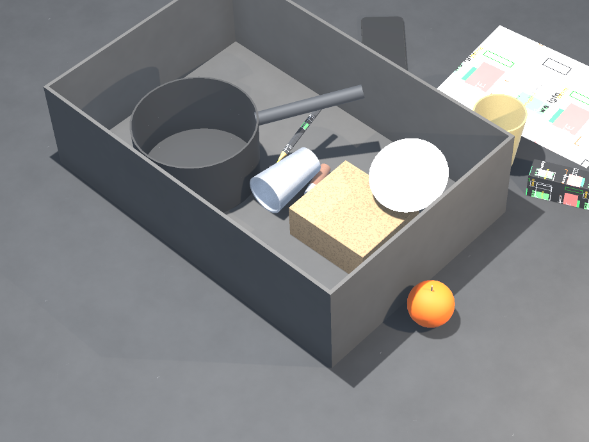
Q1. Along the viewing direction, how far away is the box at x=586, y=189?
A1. about 2.16 meters

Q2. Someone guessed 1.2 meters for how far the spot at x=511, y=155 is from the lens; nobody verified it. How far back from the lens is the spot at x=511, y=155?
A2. about 2.09 meters

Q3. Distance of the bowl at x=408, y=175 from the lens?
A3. about 2.14 meters

